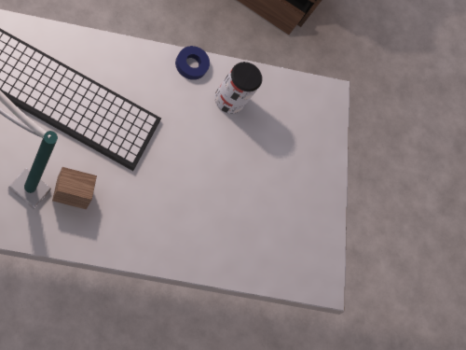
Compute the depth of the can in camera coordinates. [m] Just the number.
2.14
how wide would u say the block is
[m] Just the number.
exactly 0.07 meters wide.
0.07
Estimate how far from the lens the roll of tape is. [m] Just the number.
2.16
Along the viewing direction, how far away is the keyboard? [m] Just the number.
2.08
